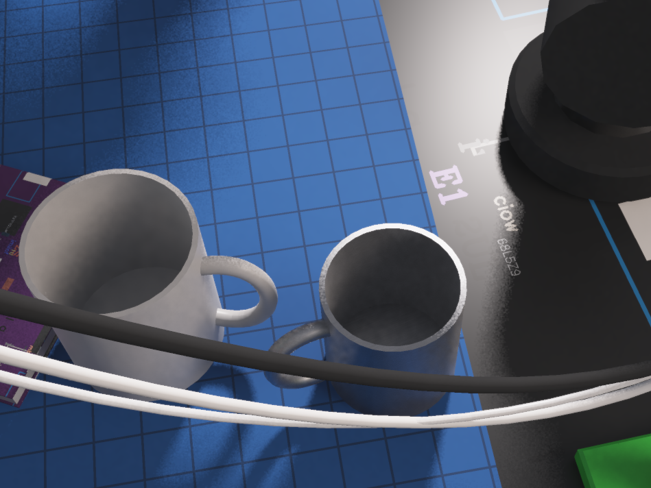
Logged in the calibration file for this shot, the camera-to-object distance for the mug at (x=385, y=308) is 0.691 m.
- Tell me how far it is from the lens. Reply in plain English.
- It's 0.691 m.
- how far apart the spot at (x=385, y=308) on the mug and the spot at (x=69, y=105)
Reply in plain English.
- It comes to 0.31 m.
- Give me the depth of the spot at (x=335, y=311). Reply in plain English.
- That's 0.654 m.
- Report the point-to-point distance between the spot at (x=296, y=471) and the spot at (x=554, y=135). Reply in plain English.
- 0.301 m
